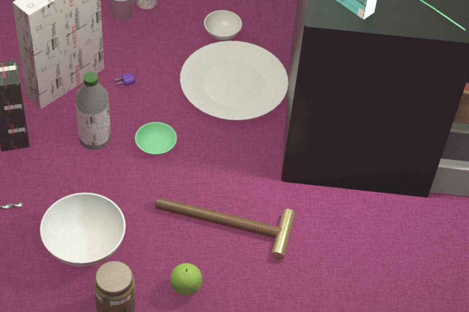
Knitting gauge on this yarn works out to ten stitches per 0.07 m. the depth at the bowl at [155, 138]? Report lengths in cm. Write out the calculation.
Actual size ≈ 9.1 cm
Edges: (135, 138), (176, 138)
Apparent size = 176 - 135 = 41 px
Focal length ≈ 1010 px
Distance from the camera = focal length * actual size / apparent size = 1010 * 9.1 / 41 = 224.2 cm
